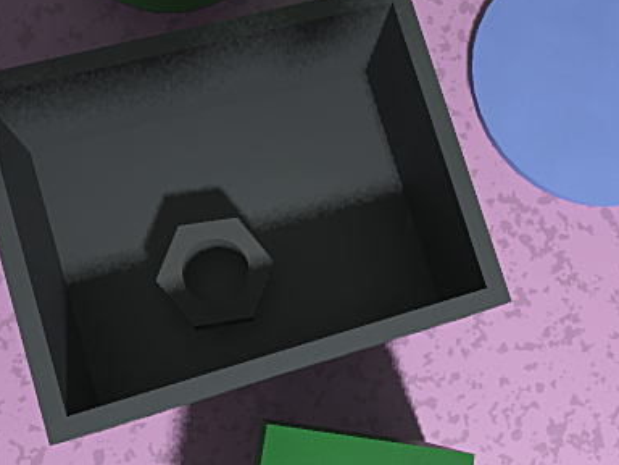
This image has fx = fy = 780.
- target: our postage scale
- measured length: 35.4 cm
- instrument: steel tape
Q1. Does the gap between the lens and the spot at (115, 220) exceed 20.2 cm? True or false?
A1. True.

